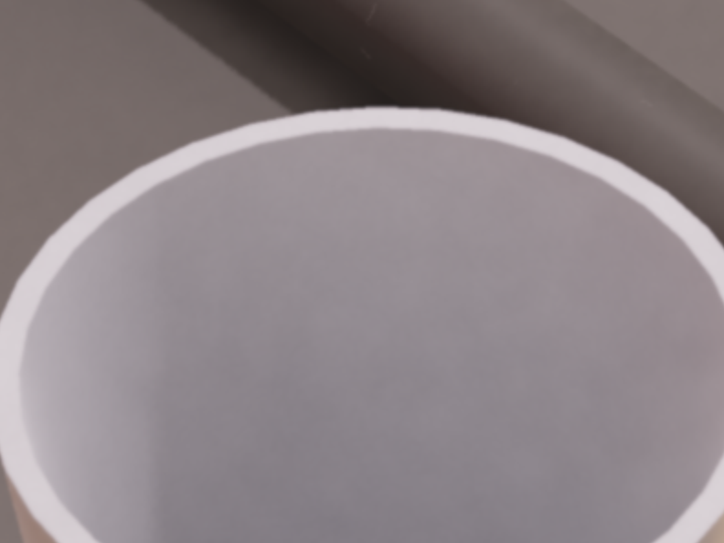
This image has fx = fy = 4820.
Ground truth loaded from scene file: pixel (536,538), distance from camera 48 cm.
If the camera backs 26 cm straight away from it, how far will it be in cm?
74 cm.
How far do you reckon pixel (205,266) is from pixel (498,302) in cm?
2.9 cm.
